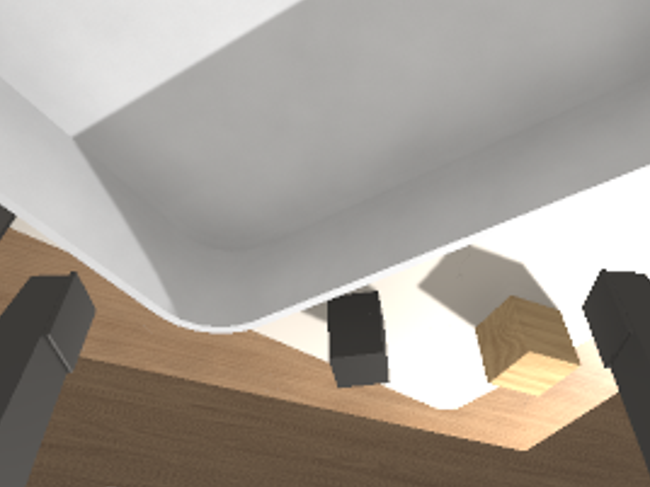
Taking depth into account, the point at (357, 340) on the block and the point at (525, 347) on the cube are 9.8 centimetres apart.
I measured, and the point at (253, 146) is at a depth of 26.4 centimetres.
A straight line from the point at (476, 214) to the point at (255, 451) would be 250.2 centimetres long.
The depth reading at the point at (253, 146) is 26.4 centimetres.
